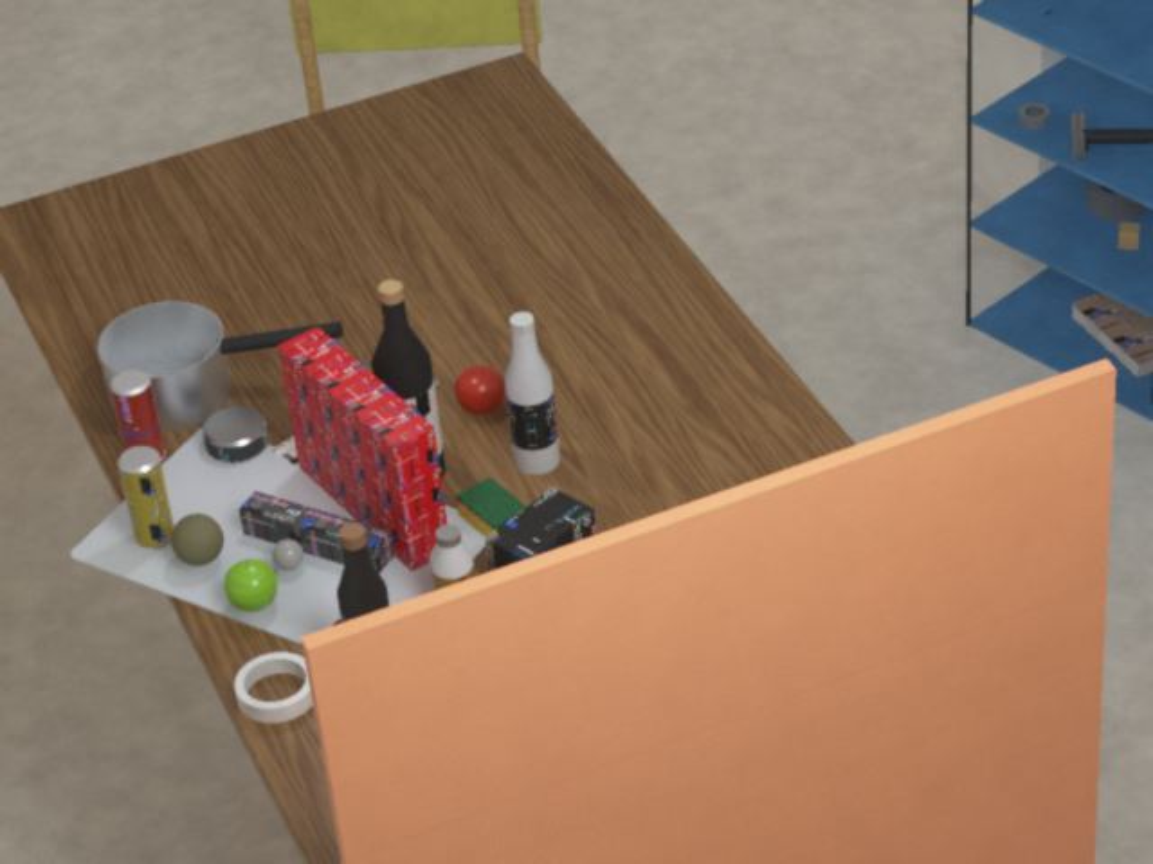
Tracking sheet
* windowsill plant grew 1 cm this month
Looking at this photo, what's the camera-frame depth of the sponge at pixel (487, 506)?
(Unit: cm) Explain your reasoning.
Physical span: about 6.5 cm
Opposite edges: (466, 520), (506, 490)
Span in pixels = sqrt((506 - 466)^2 + (520 - 490)^2) = 50 px
Focal length: about 3070 px
Depth = focal length * physical span / span in pixels = 3070 * 6.5 / 50 = 399.1 cm
